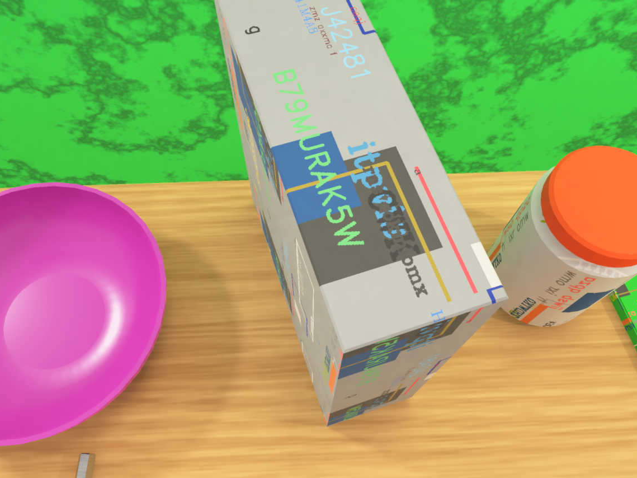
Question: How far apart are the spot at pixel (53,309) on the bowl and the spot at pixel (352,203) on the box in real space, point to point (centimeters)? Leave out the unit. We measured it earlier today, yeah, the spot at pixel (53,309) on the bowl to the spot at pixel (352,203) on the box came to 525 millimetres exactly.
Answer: 52.5

